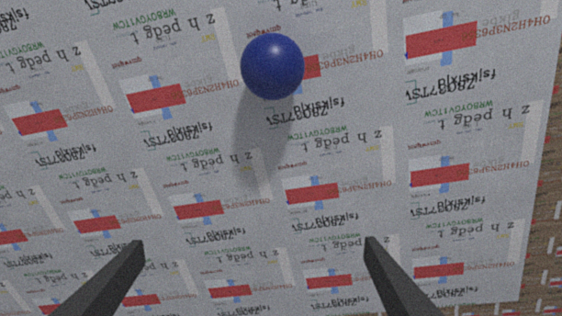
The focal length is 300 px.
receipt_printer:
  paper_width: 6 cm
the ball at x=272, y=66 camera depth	27 cm
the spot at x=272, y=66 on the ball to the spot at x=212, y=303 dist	42 cm
